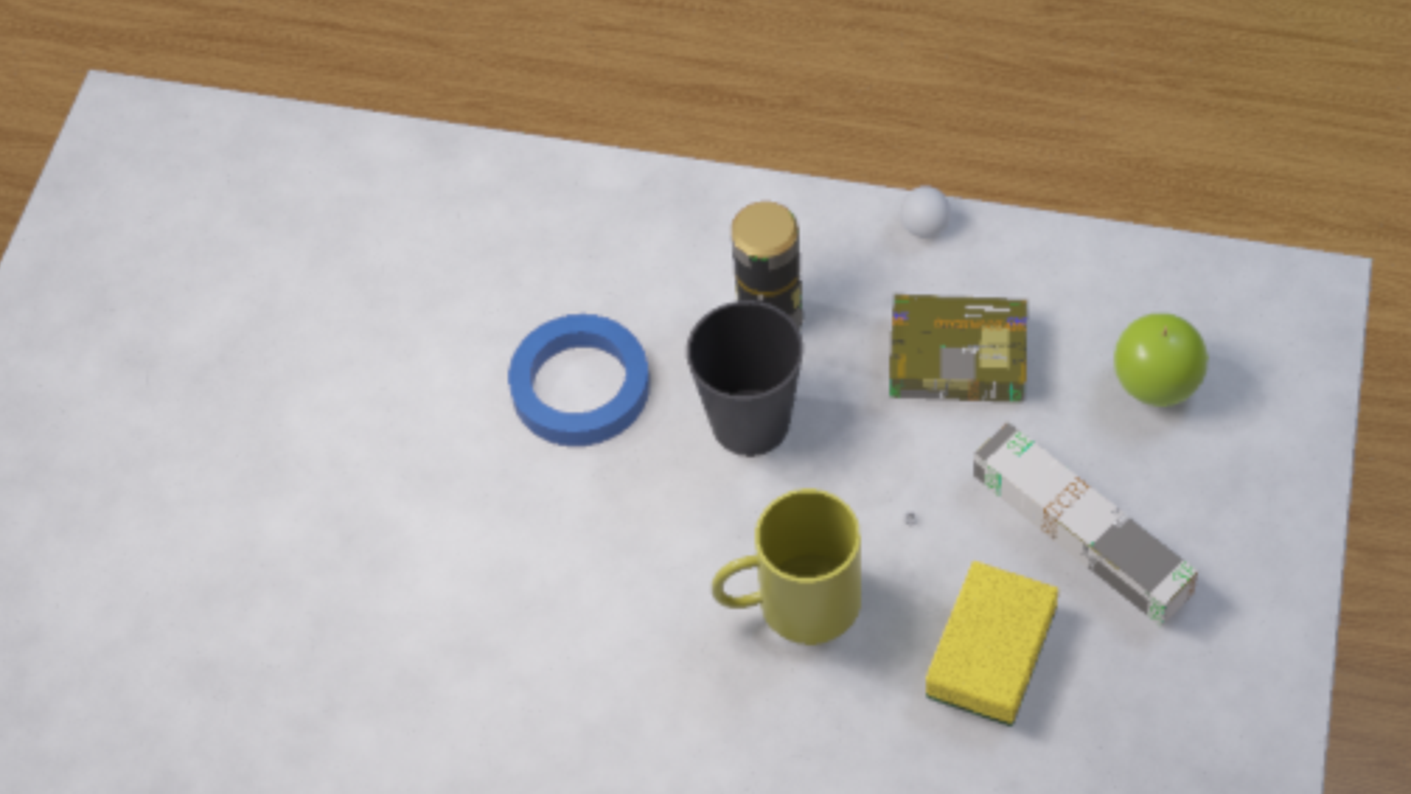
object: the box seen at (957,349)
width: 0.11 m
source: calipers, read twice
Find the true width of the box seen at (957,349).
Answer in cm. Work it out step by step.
Real span: about 11.0 cm, as given
So the width is 11.0 cm.
